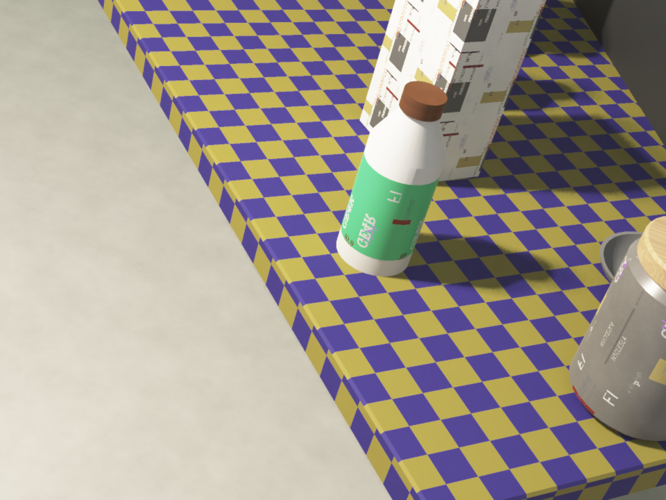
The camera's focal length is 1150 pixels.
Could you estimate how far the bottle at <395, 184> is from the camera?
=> 78.3 cm
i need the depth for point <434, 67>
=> 89.2 cm
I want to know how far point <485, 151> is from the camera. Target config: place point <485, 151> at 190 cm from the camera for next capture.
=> 95.2 cm
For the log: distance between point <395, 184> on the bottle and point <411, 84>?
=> 6.8 cm
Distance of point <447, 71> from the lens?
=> 87.9 cm
